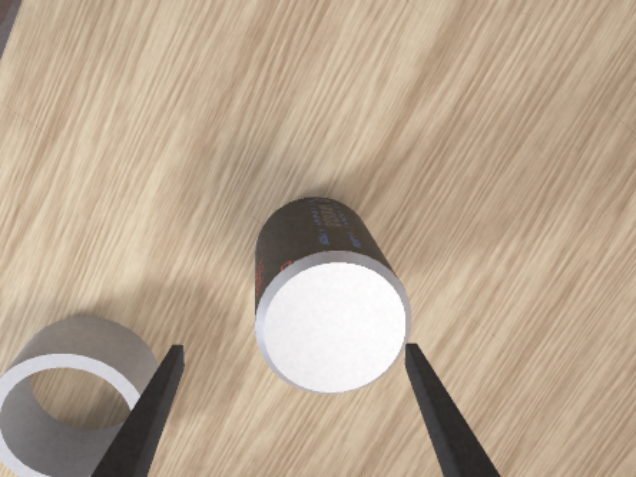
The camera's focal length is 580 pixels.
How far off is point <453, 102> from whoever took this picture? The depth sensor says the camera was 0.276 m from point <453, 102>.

0.276 m

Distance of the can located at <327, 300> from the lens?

about 0.207 m

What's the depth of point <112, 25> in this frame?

about 0.25 m

